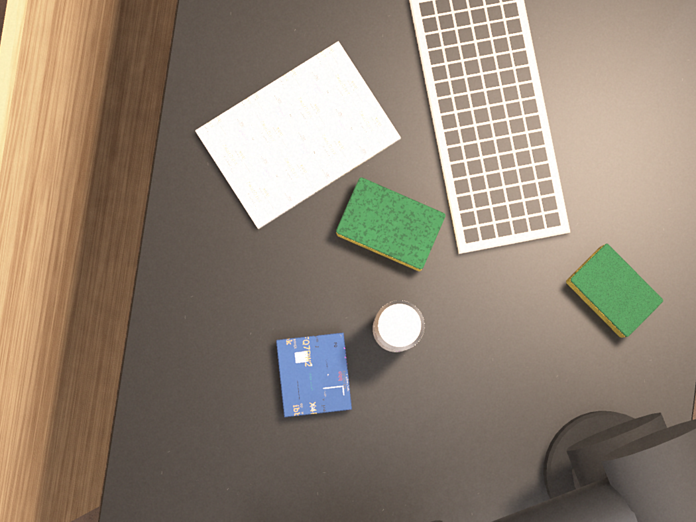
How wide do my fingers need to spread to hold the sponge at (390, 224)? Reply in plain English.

It's about 0.07 m across.

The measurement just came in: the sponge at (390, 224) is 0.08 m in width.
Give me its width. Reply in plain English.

From what you told me, 0.08 m.

